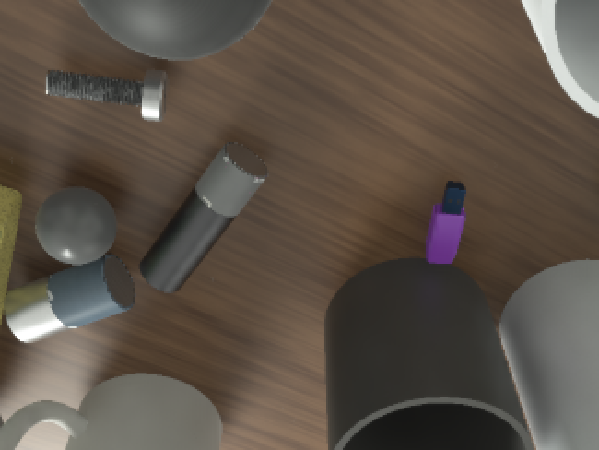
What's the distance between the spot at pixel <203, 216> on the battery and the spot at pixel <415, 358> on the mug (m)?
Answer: 0.101
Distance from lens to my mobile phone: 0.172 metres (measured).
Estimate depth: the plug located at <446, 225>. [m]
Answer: 0.316
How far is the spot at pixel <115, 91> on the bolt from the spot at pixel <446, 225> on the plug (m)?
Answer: 0.144
